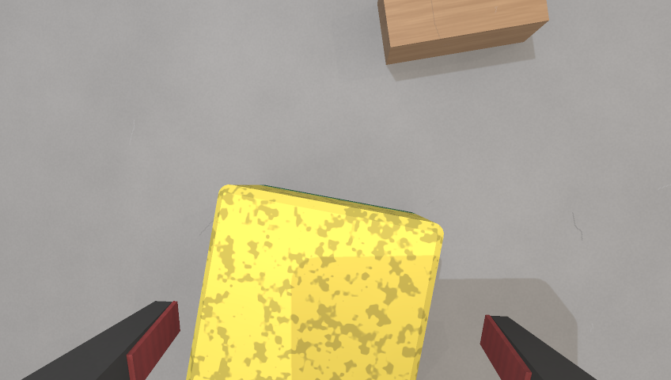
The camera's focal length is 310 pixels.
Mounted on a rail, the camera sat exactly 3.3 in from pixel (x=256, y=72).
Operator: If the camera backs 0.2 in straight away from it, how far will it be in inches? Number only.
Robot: 3.5
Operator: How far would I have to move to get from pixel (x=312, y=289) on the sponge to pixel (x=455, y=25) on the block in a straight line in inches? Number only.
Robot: 2.5
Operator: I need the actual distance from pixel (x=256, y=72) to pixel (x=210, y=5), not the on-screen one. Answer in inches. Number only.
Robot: 0.9
